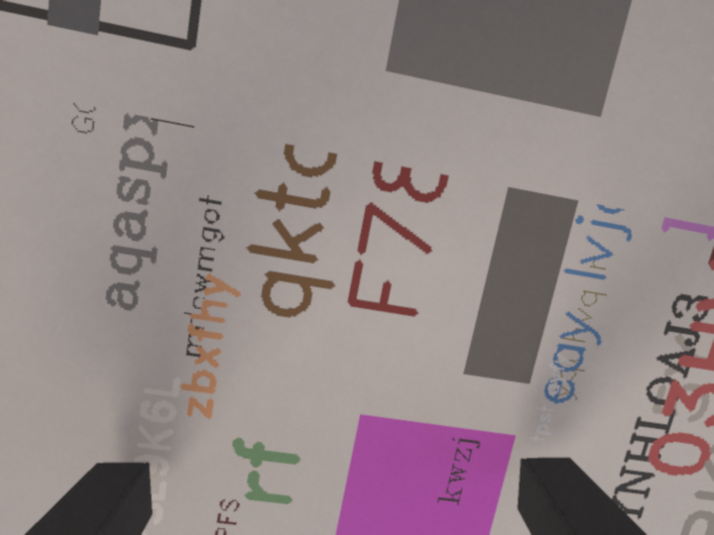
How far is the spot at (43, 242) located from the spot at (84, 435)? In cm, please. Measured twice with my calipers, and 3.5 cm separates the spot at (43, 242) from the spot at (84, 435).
3.5 cm
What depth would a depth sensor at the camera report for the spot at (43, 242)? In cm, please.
approx. 8.6 cm
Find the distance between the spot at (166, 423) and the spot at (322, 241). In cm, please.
approx. 4.3 cm
